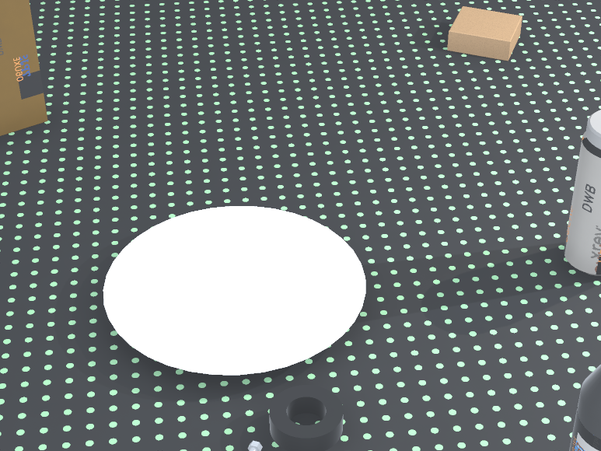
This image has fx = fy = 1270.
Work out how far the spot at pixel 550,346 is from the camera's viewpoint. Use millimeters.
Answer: 1102
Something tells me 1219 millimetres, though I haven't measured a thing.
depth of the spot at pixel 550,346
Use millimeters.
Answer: 1102
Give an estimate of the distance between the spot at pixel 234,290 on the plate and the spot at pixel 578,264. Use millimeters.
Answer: 321
